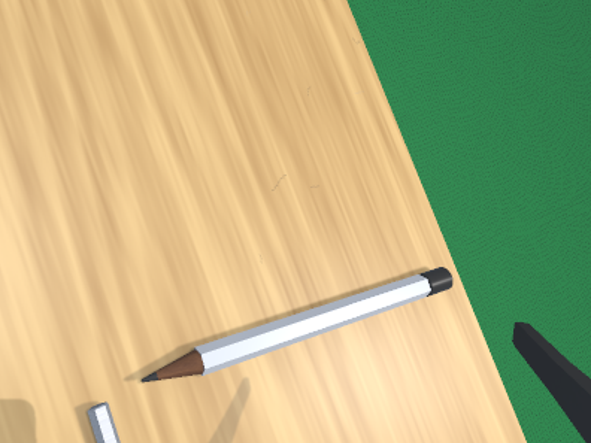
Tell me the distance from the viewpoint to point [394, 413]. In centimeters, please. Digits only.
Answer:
25.9
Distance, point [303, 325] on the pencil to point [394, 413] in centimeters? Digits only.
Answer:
5.8
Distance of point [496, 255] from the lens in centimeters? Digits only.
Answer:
137.7
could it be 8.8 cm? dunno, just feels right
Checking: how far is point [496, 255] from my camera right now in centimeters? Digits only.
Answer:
137.7
